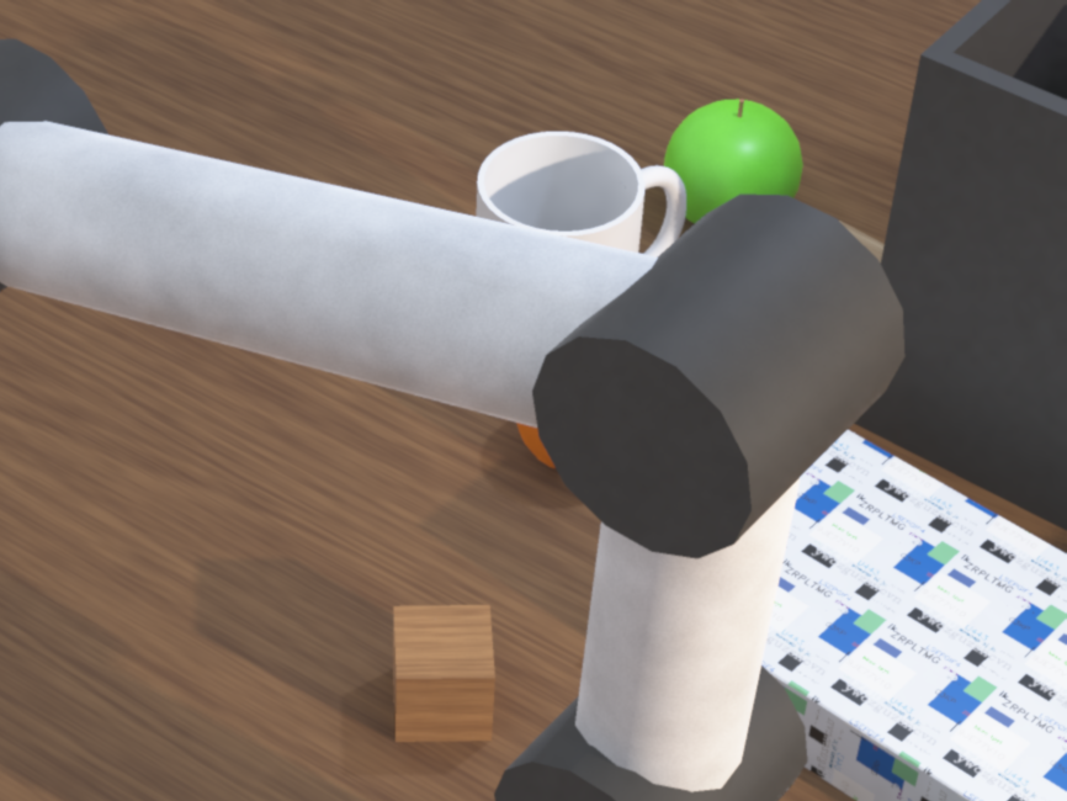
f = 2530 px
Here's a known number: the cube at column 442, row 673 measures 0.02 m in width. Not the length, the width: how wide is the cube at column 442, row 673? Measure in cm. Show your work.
Real size ≈ 2.0 cm (your figure)
There's nothing to calculate: the width is 2.0 cm.
